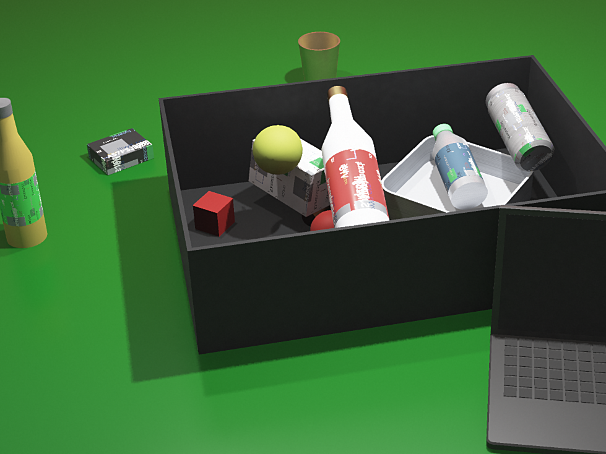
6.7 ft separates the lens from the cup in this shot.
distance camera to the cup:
6.7 ft
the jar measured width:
0.2 ft
